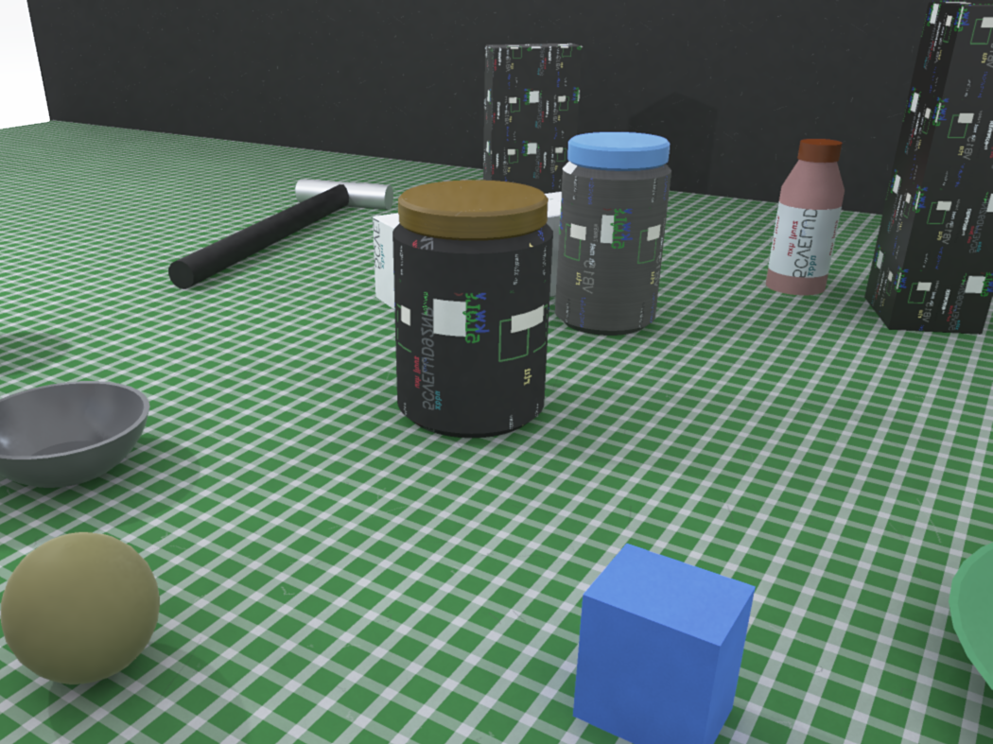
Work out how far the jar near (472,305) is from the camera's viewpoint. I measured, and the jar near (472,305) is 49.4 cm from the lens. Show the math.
Depth ~ 49.4 cm (given)
So the depth is 49.4 cm.
